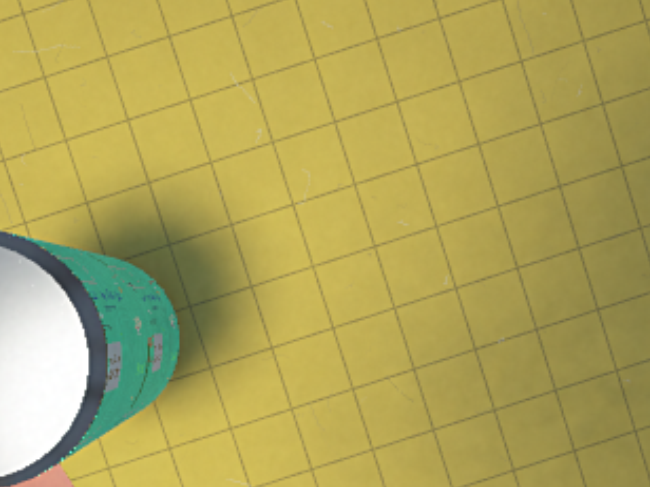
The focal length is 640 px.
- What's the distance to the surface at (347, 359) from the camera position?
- 281 mm
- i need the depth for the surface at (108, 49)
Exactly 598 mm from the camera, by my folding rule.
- 598 mm
